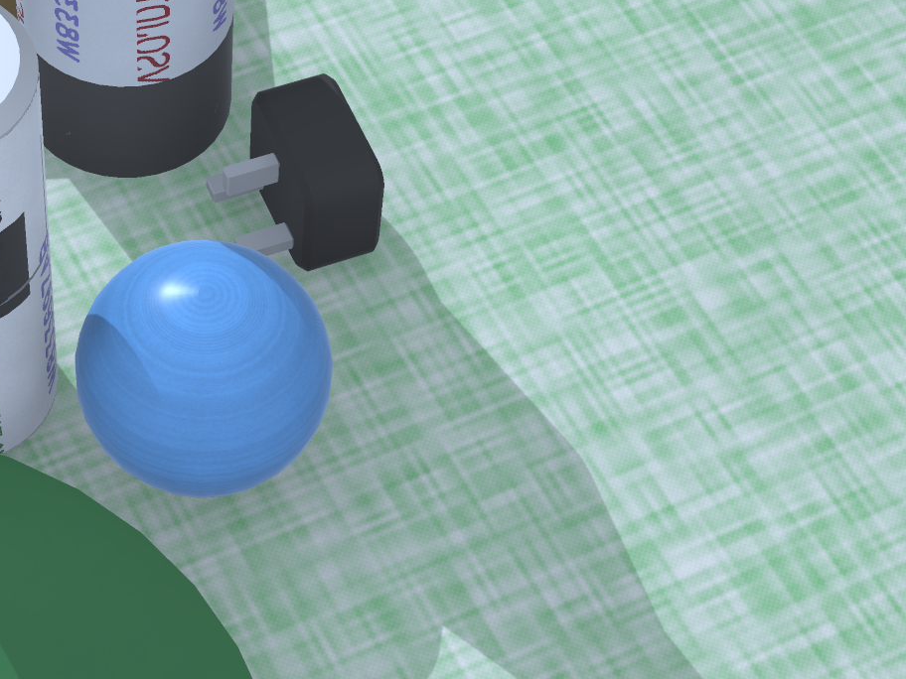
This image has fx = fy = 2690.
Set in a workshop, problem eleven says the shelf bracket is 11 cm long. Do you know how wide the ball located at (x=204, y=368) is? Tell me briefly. Maybe 6.4 cm.
